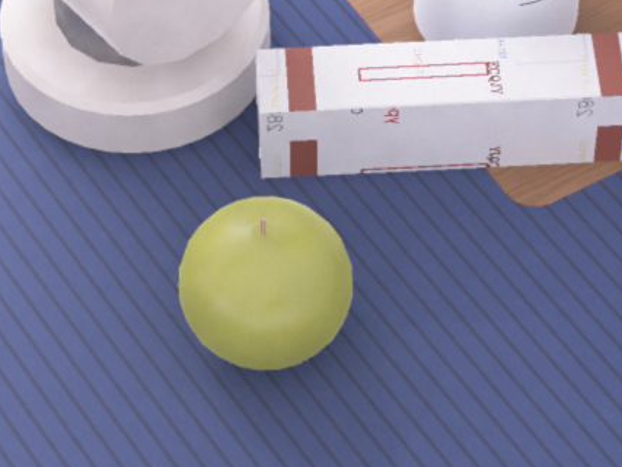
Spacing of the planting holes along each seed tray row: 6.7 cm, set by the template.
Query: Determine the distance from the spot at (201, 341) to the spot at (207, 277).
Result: I'd say 3.6 cm.
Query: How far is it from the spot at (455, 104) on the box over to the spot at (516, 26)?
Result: Approximately 6.6 cm.
